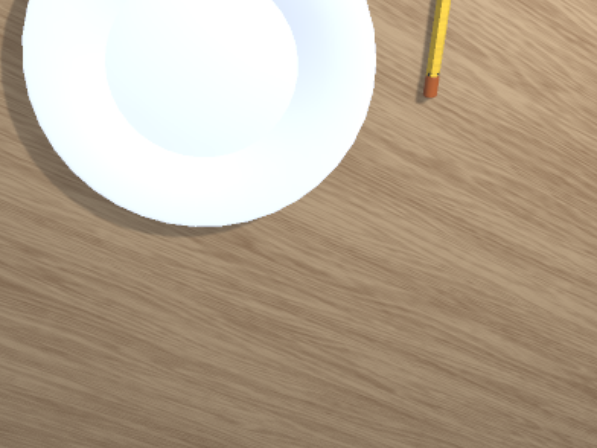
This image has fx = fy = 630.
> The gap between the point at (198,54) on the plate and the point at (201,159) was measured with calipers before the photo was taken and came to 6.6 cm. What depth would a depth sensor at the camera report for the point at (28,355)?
It's 46.2 cm away.
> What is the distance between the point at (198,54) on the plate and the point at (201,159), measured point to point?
It comes to 6.6 cm.
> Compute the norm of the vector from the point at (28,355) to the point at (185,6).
29 cm
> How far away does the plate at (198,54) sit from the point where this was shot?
It's 35.2 cm away.
